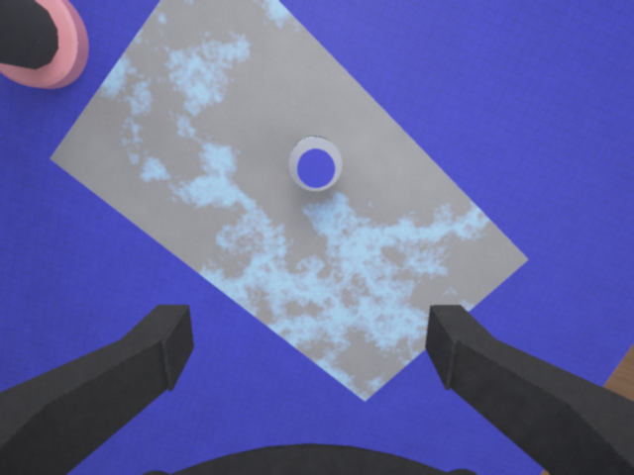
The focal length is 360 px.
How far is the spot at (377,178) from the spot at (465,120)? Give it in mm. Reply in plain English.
The straight-line distance between the spot at (377,178) and the spot at (465,120) is 106mm.
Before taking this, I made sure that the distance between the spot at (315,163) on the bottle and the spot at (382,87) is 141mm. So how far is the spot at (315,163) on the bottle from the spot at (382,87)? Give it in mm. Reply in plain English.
The vector from the spot at (315,163) on the bottle to the spot at (382,87) has a length of 141mm.
